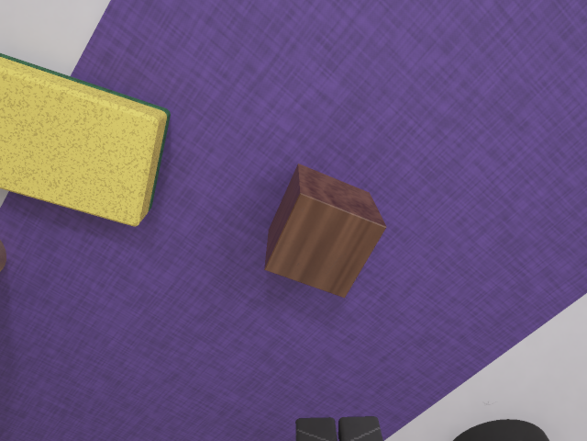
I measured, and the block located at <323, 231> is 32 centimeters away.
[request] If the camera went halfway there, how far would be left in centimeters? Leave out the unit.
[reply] 16
